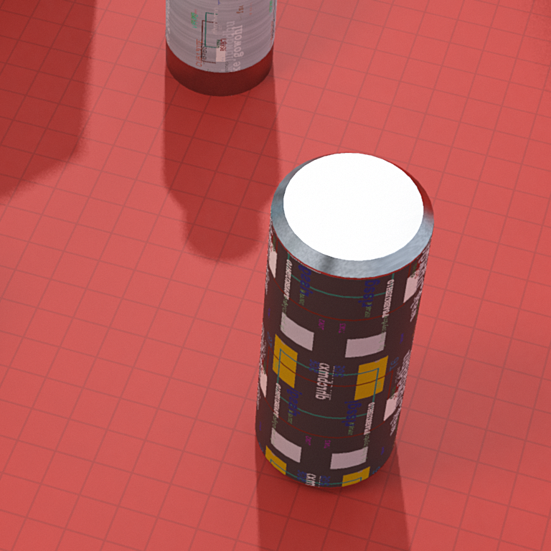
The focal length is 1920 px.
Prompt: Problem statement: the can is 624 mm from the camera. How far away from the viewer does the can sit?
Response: 624 mm.

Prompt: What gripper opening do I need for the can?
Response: Around 52 mm.

